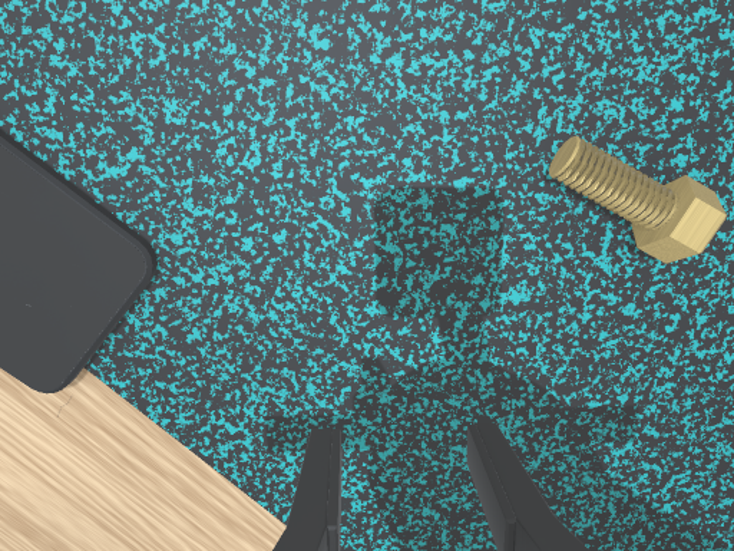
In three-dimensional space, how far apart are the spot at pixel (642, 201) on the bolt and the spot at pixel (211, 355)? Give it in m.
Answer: 0.167
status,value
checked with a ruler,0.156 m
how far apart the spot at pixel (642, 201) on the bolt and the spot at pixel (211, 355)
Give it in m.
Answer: 0.156
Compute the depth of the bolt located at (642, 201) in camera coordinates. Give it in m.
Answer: 0.162
